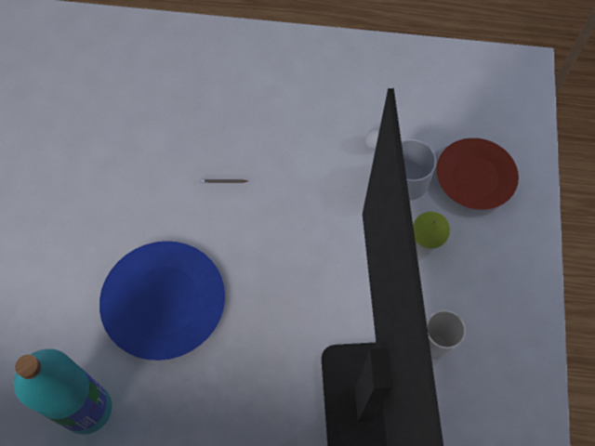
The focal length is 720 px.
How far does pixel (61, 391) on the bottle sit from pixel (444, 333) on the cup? About 25.6 in
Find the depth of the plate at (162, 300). About 52.2 in
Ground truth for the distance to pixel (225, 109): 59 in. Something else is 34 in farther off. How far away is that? 93 in
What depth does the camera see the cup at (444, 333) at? About 50 in
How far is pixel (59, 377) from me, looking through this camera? About 39.6 in
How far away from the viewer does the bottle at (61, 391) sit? About 39.8 in
